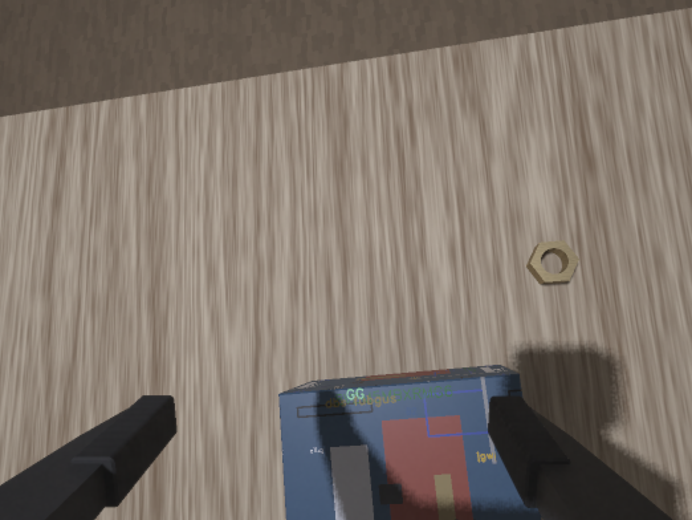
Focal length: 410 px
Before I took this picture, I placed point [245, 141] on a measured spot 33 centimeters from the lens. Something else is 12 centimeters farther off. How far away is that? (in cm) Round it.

Going by the figure you gave, it's 45 centimeters.

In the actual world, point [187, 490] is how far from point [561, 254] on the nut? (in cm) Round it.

I get 30 centimeters.

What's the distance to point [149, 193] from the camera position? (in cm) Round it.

That's 34 centimeters.

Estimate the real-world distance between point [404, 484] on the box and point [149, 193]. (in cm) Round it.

I get 28 centimeters.

